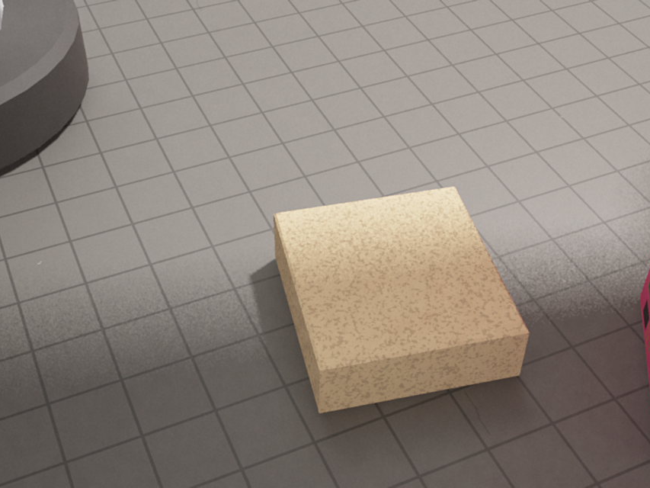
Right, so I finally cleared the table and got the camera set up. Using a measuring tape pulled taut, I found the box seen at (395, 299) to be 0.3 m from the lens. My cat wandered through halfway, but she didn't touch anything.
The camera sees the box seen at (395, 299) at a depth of 0.3 m.
